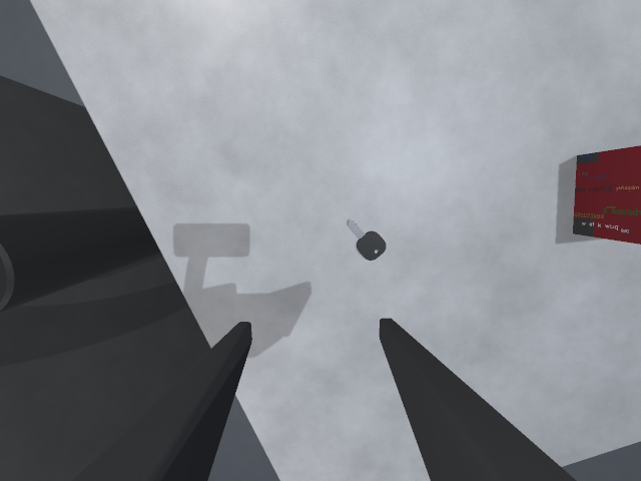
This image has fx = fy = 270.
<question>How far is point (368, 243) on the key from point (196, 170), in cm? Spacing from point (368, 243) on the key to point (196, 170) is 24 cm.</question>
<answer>24 cm</answer>
